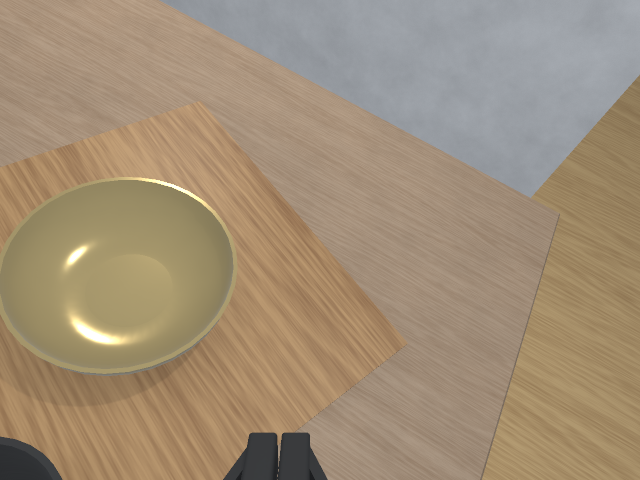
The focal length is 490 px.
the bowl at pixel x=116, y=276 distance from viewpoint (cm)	38.1
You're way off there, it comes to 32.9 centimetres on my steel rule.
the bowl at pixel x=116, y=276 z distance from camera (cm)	32.9
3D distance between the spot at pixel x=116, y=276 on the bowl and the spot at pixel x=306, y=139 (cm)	20.5
